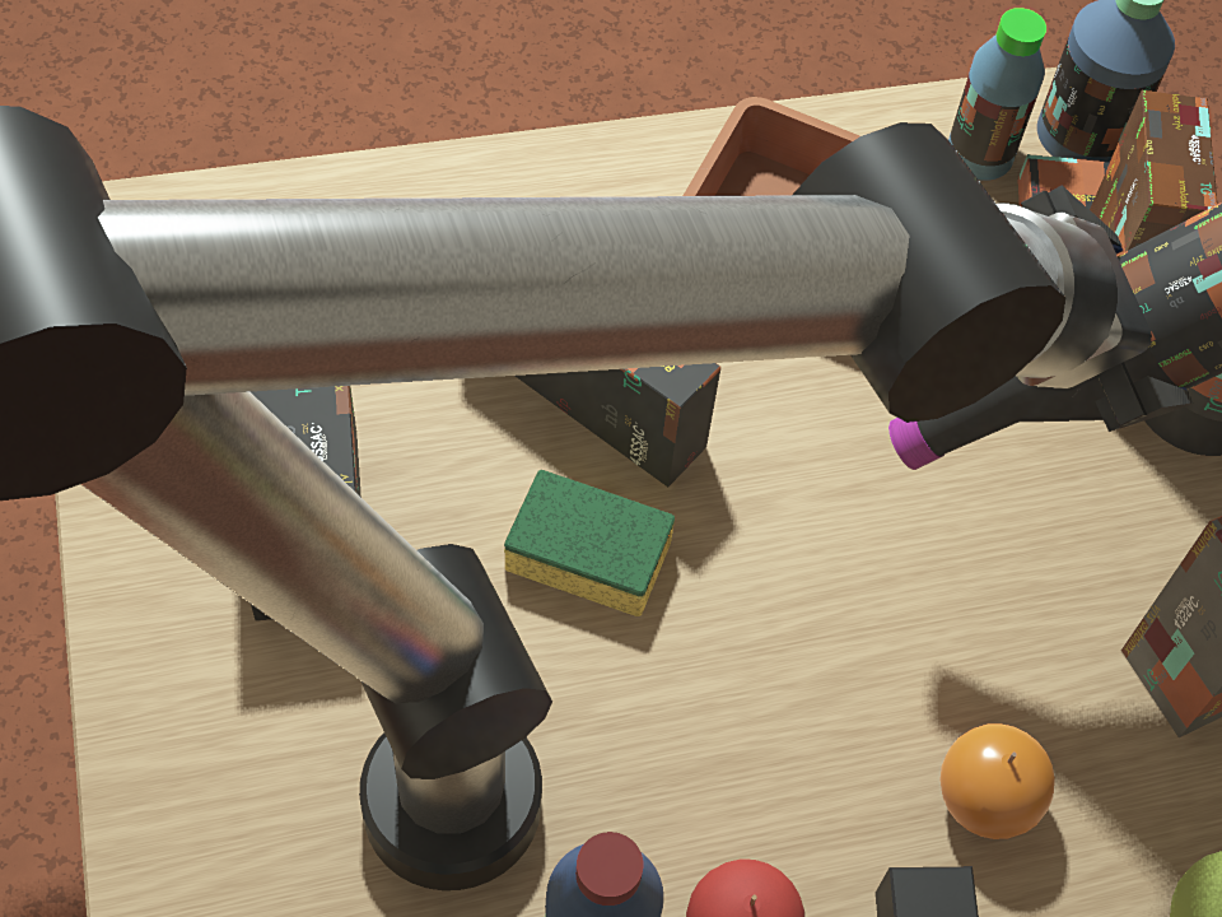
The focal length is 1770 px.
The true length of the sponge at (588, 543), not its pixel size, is 0.088 m.
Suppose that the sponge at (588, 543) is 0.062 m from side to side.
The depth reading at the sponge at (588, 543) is 1.015 m.
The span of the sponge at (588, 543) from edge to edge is 0.062 m.
